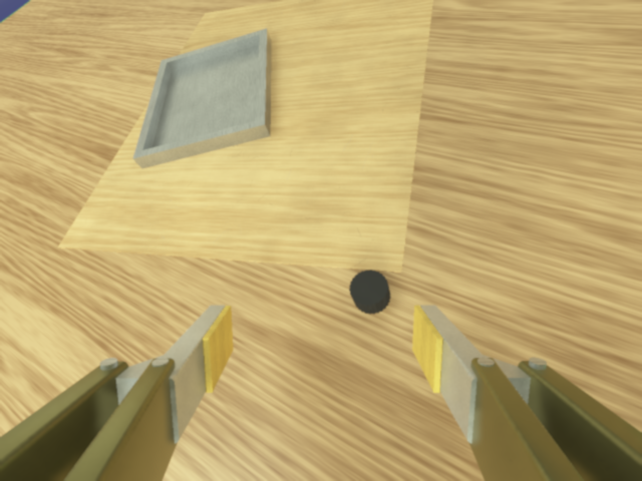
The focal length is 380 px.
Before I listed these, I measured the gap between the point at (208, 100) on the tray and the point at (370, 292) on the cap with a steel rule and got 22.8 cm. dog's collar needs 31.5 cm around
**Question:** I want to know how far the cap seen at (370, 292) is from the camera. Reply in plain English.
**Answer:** 18.1 cm.

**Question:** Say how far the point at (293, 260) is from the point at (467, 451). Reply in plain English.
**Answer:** It comes to 12.1 cm.

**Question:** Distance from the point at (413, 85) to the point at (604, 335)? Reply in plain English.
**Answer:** It comes to 19.1 cm.

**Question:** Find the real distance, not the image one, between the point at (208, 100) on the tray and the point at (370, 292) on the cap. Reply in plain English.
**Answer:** According to the information above, 22.8 cm.

